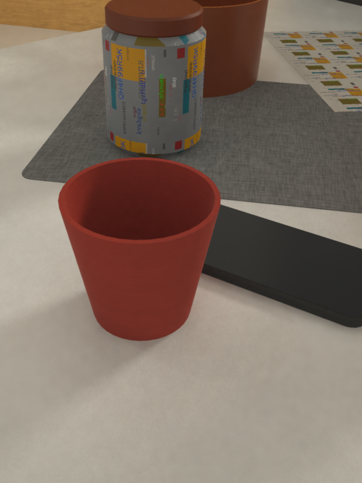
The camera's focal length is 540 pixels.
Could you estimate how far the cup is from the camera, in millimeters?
268 millimetres.
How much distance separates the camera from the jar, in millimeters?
438 millimetres.
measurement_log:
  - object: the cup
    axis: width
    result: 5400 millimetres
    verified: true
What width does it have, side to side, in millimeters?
5400 millimetres can't be right. It looks like about 76 millimetres.
